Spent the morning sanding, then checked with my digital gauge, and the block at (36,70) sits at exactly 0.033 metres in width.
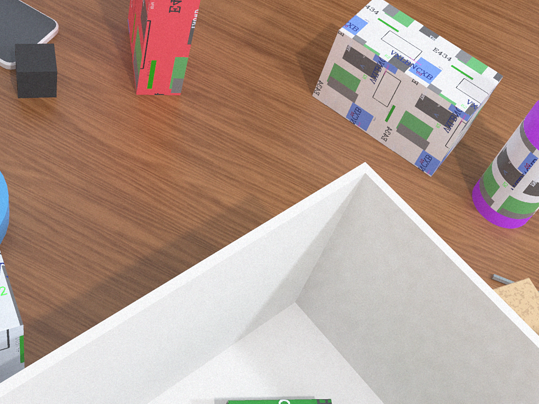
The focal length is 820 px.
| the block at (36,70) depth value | 0.678 metres |
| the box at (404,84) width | 0.136 metres |
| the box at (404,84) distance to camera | 0.689 metres |
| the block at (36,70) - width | 0.033 metres |
